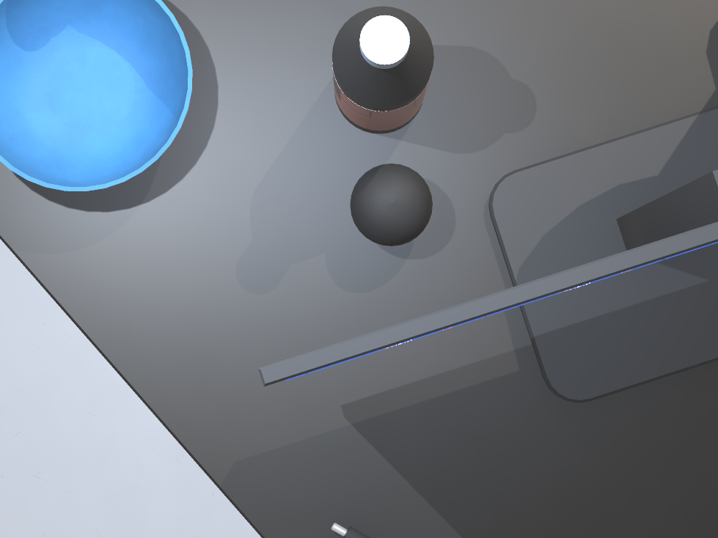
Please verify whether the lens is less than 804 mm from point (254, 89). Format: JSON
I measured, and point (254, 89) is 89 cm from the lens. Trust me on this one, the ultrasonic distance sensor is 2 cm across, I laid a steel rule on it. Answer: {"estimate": false}
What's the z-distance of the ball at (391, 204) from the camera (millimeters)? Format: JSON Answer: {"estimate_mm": 837}
